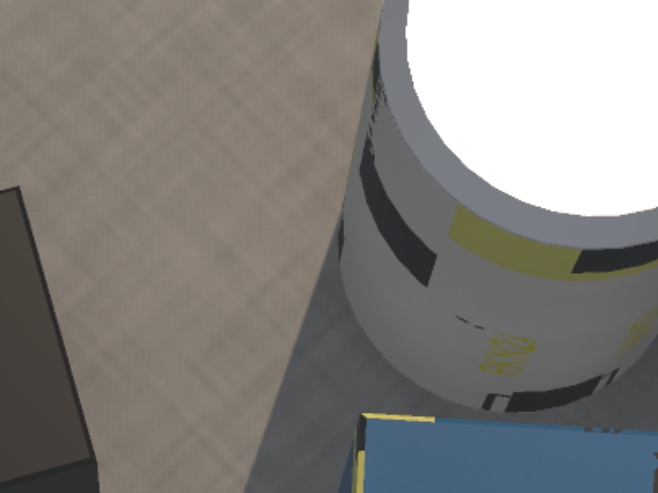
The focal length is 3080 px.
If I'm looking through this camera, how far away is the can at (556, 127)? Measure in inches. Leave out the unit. 19
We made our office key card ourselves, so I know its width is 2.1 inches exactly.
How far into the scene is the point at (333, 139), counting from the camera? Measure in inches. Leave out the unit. 23.9
